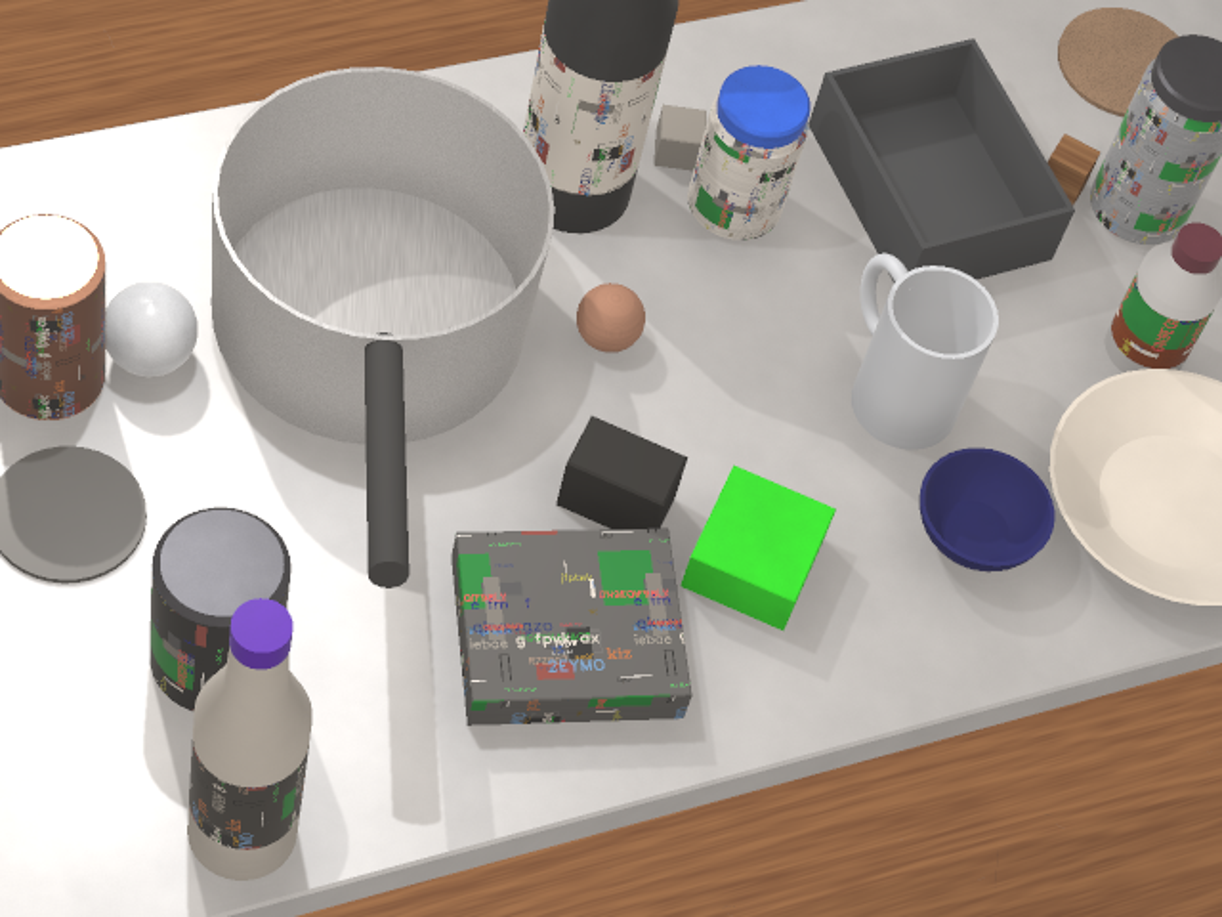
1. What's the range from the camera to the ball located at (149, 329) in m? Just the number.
1.68
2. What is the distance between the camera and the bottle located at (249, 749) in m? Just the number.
1.44
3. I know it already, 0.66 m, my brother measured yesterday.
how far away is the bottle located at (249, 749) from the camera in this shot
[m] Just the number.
0.66
